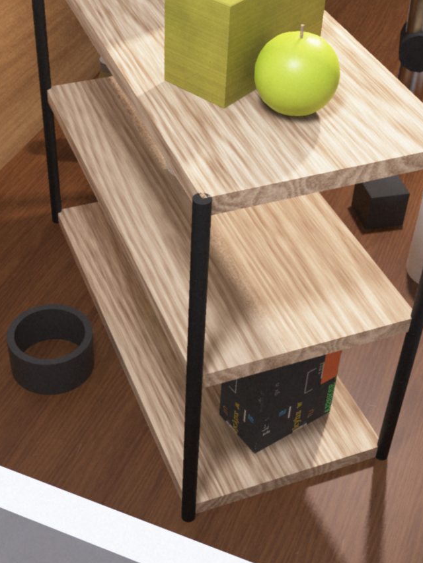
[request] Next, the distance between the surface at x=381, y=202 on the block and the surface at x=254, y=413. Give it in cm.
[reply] 42.4 cm.
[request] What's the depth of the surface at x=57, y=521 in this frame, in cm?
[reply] 42.6 cm.
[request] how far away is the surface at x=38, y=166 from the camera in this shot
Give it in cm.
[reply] 130.2 cm.
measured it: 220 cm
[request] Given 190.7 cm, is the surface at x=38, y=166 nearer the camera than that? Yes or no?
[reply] No.
